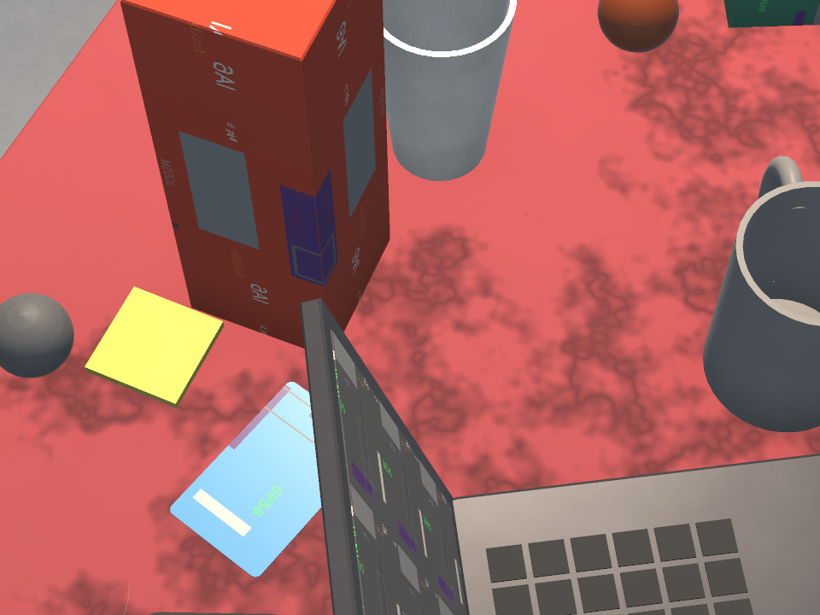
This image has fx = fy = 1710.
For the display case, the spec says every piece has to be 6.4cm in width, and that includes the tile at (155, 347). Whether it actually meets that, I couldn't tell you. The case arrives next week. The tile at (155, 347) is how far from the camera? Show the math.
Physical size ~ 4.9 cm
Edge pixels: (109, 328), (200, 365)
Size in pixels = sqrt((200 - 109)**2 + (365 - 328)**2) = 98 px
Distance = focal length * physical size / size in pixels = 1710 * 4.9 / 98 = 85.5 cm
